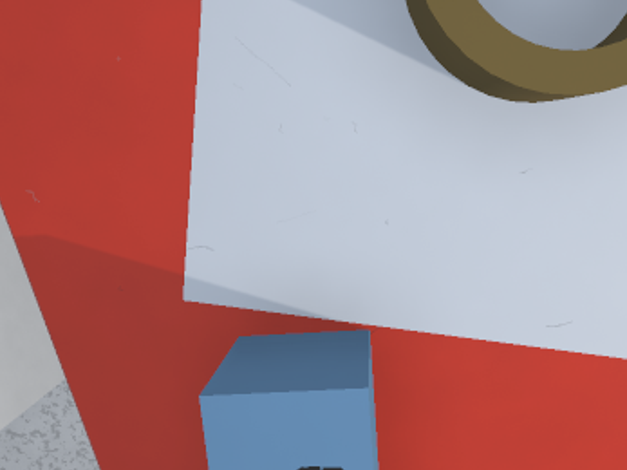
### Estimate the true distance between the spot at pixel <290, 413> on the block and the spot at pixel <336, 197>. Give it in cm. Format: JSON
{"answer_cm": 8.8}

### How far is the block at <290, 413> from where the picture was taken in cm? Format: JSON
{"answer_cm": 19.5}

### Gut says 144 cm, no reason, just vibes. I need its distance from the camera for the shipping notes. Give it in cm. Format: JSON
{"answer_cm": 19.5}

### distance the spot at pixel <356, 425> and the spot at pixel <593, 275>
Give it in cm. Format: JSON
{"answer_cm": 11.8}

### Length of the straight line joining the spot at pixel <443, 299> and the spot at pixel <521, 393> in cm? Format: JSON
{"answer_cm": 5.4}

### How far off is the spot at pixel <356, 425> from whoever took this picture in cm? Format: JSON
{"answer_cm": 19.3}

